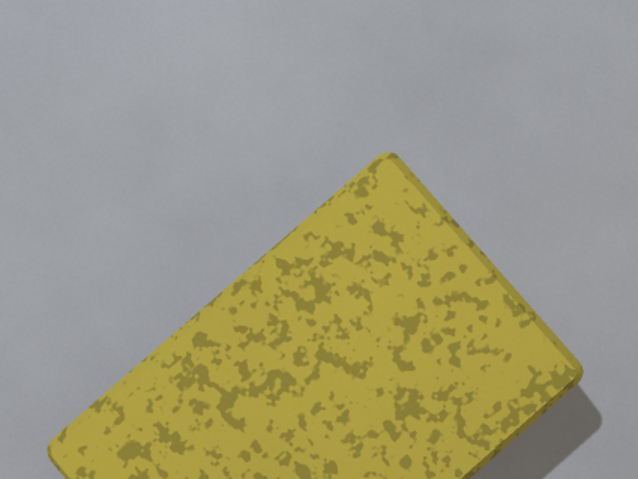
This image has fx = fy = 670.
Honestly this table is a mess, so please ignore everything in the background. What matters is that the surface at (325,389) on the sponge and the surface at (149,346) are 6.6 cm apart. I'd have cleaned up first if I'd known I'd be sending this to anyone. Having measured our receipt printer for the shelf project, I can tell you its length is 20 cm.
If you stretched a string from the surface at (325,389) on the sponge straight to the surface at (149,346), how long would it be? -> 6.6 cm
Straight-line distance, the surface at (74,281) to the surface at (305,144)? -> 7.9 cm
